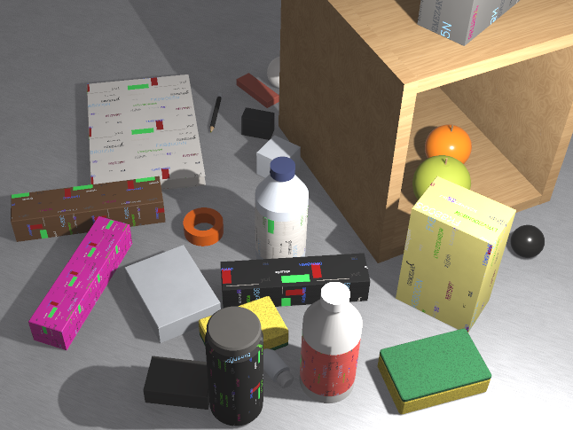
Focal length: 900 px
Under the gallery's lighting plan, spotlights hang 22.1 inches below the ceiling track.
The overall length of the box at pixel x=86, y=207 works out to 7.7 inches.
